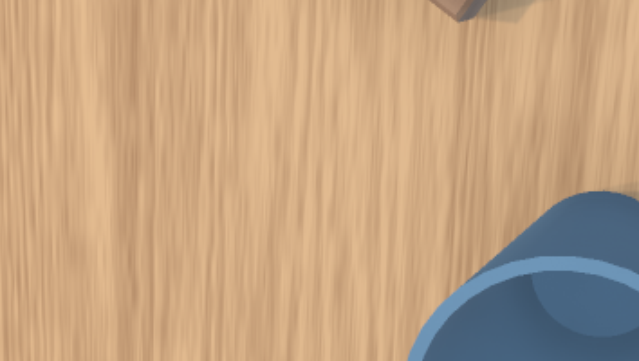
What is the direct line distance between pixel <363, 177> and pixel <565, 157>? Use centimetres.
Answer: Just about 6.3 cm.
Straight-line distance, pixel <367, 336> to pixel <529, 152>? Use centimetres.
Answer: I get 8 cm.
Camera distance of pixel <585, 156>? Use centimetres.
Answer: 31.3 cm from the camera.
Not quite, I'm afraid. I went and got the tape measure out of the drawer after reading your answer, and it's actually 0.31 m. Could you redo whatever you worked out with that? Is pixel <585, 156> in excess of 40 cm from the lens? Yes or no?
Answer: No
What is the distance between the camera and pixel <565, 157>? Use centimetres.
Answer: 31.2 cm.
